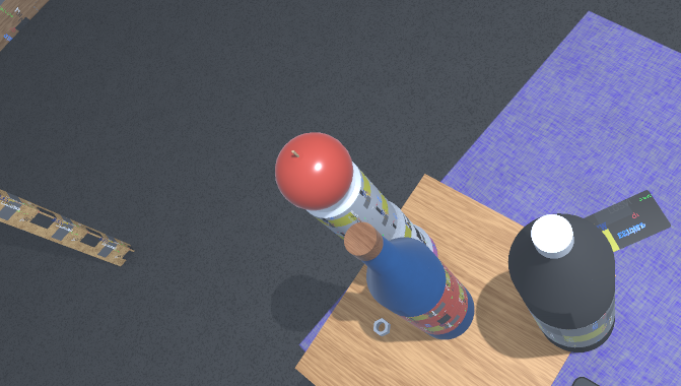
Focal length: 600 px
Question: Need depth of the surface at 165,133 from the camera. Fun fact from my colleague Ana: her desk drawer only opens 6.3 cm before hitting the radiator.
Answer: 205.9 cm

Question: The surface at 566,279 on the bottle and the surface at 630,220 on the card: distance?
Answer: 31 cm

